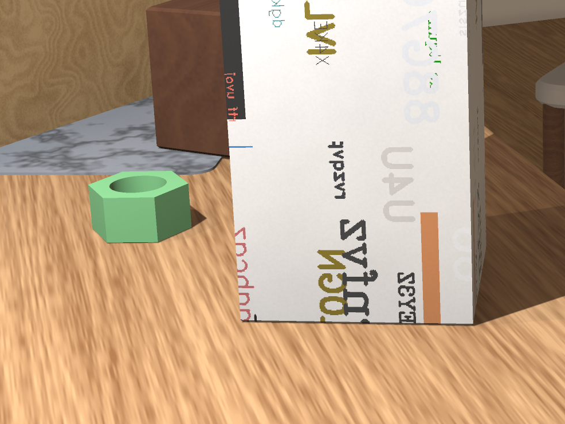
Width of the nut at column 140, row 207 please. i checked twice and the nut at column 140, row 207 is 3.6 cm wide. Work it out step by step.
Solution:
True size: about 3.6 cm (given)
There's nothing to calculate: the width is 3.6 cm.
